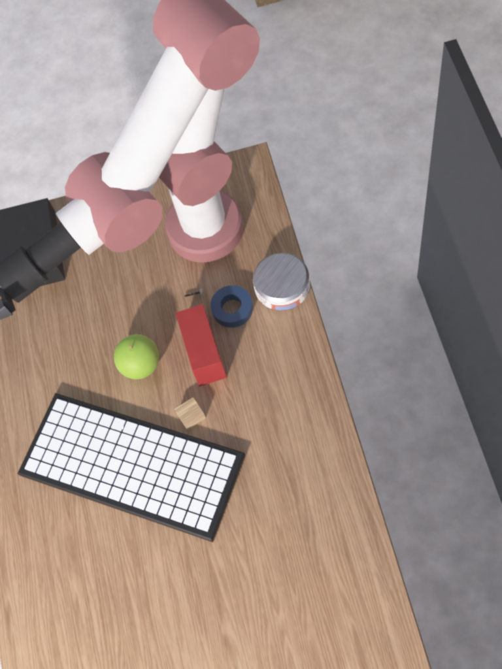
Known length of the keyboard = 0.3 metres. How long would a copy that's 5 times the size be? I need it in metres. 1.5 metres.
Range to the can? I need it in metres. About 1.36 metres.
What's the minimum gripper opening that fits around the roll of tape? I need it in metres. About 0.06 metres.
